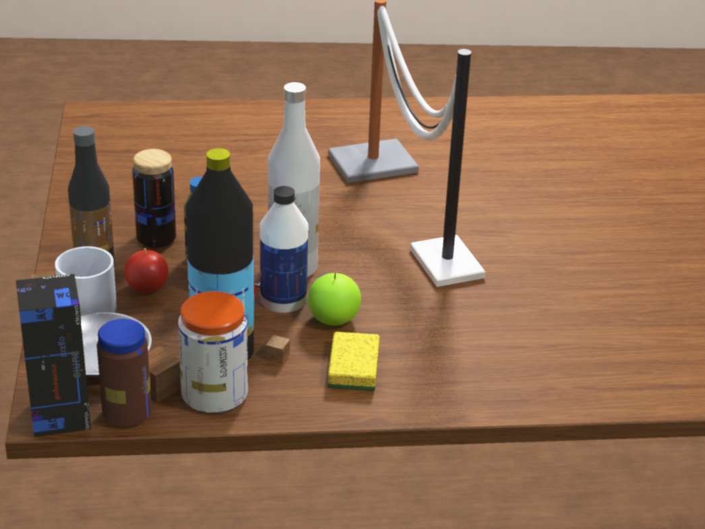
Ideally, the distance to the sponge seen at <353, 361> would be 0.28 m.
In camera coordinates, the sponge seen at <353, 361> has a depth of 1.92 m.
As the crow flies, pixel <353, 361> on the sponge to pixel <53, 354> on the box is 0.41 m.
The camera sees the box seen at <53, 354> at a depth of 1.74 m.
